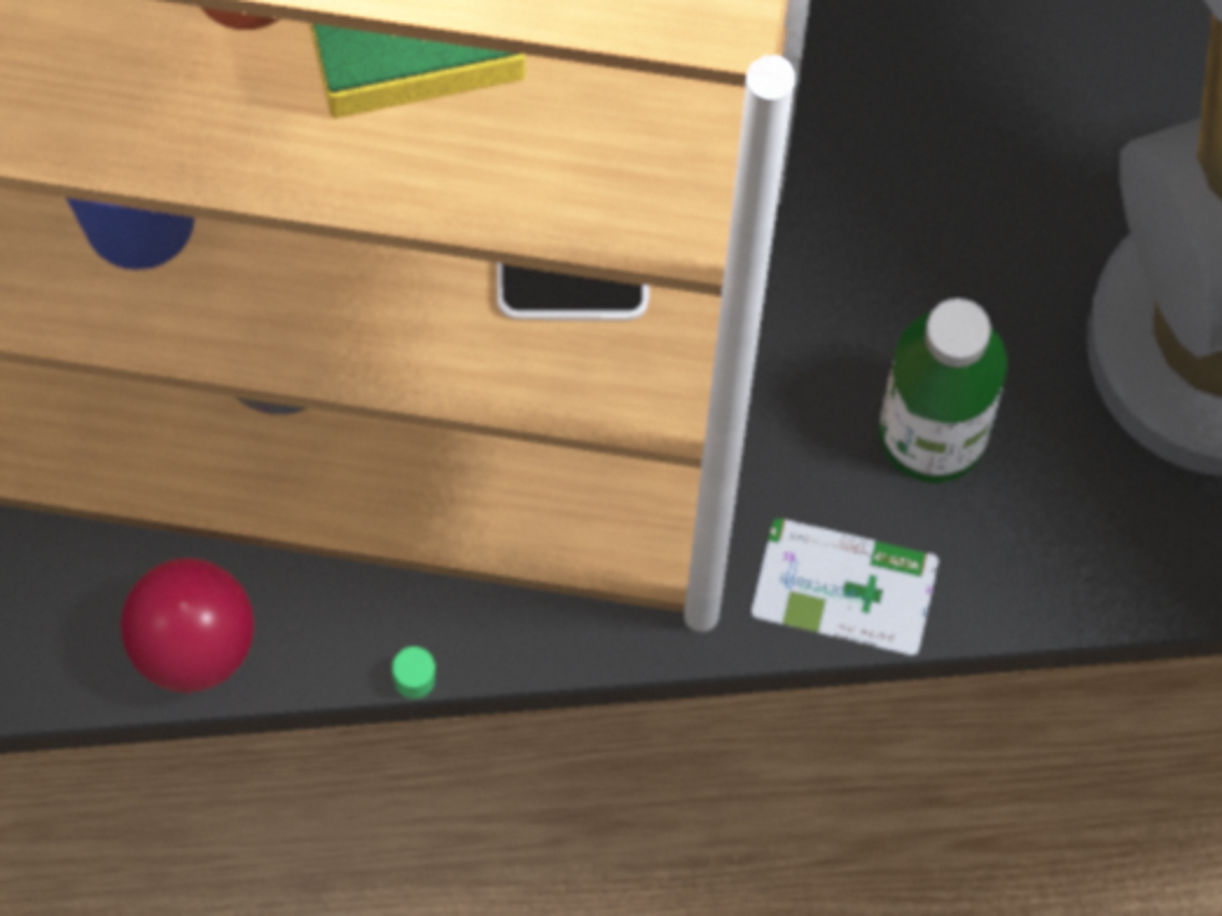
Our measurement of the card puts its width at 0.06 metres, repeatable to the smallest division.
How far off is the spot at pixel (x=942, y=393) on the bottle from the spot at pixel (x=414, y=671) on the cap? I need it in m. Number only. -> 0.35
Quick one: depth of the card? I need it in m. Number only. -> 2.94
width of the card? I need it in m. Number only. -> 0.06
